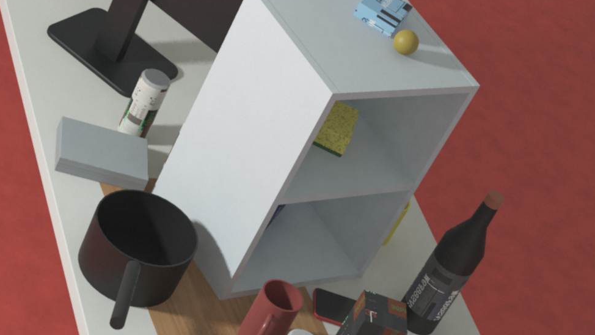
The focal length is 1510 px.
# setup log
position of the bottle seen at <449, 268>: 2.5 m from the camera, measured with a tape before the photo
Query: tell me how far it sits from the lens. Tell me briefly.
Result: The range from the camera to the bottle seen at <449, 268> is 2.5 m.
